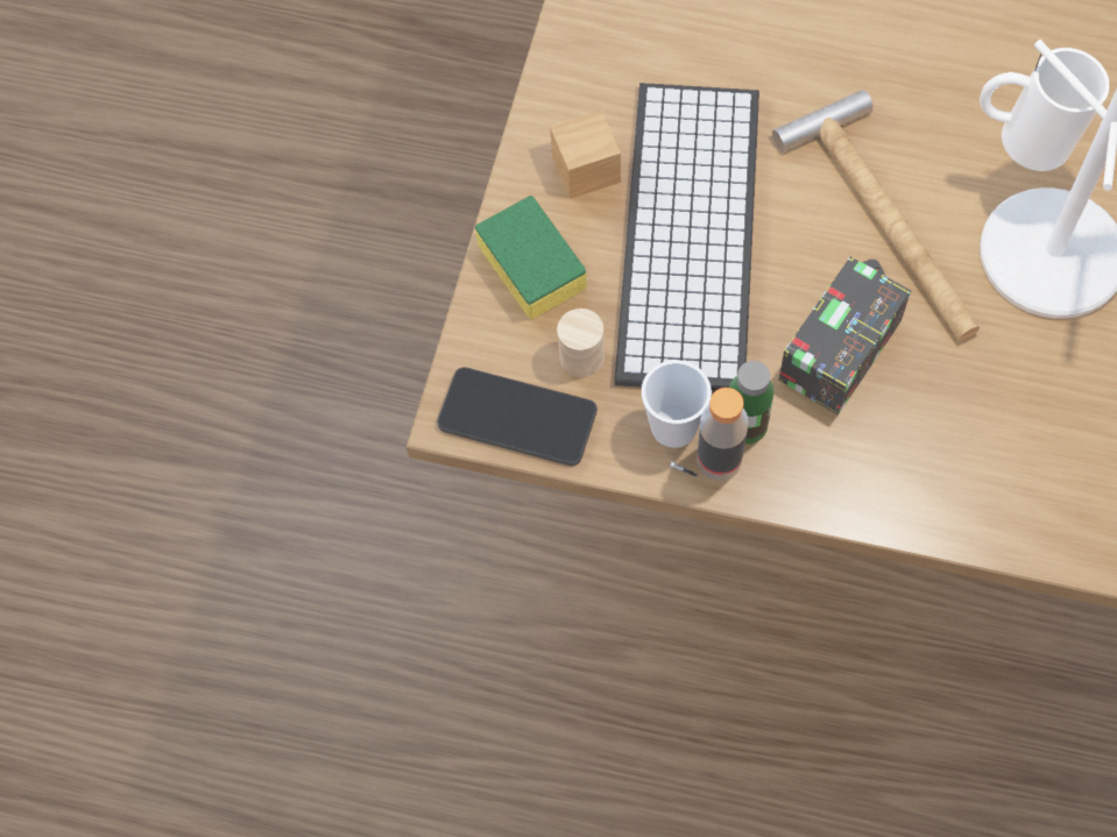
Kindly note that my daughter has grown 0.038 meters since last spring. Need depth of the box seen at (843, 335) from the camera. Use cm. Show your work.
Real size ≈ 14.1 cm
Endpoints: (803, 394), (883, 275)
Apparent size = √((883 − 803)² + (394 − 275)²) = 143 px
Focal length ≈ 1680 px
Depth = focal length × real size ÷ apparent size = 1680 × 14.1 ÷ 143 = 165.7 cm
